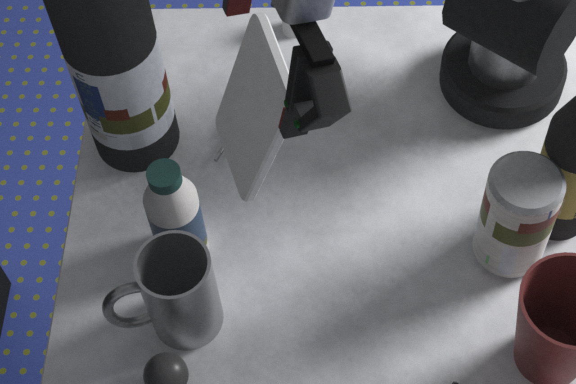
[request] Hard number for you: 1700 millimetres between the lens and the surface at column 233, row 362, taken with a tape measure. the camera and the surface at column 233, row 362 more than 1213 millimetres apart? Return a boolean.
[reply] true
